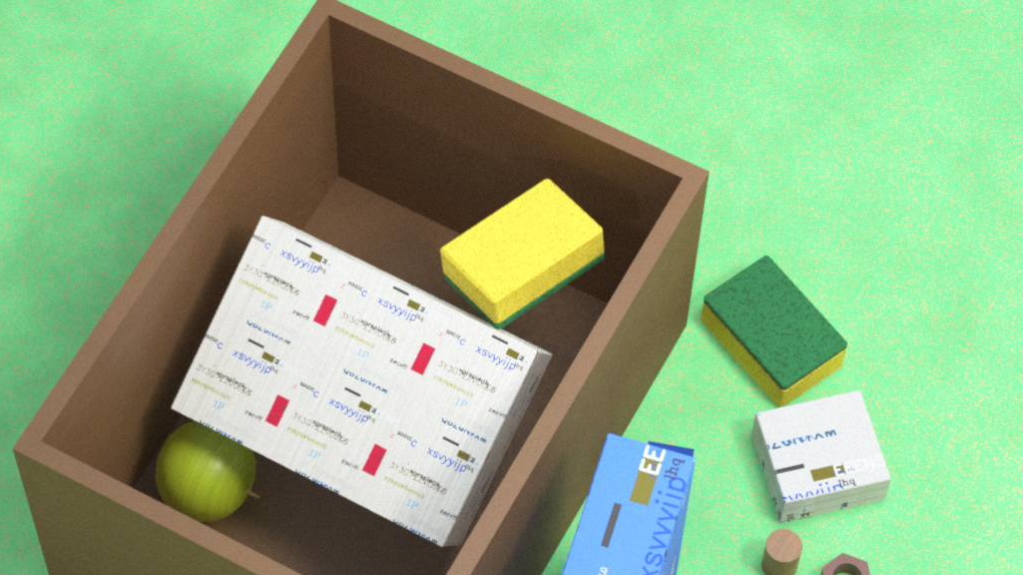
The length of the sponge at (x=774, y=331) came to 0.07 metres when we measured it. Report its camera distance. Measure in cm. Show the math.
Physical size = 7.0 cm (from the question)
Endpoints: (728, 280), (819, 382)
Apparent size = sqrt((819 - 728)^2 + (382 - 280)^2) = 137 px
Focal length: about 3070 px
Distance = focal length * physical size / apparent size = 3070 * 7.0 / 137 = 156.9 cm
